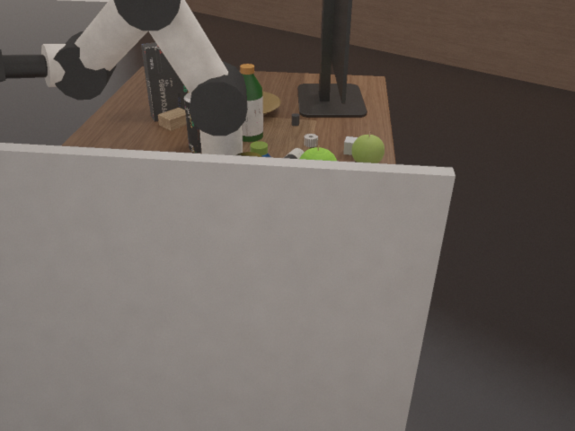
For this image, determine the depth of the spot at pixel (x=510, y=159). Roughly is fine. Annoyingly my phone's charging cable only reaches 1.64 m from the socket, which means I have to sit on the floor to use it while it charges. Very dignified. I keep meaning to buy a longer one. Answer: 2.7 m
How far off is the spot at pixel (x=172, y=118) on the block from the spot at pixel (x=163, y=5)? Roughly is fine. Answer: 0.46 m
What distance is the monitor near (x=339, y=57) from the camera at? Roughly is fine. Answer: 1.2 m
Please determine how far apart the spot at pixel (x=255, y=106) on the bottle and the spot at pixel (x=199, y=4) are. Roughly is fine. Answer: 4.38 m
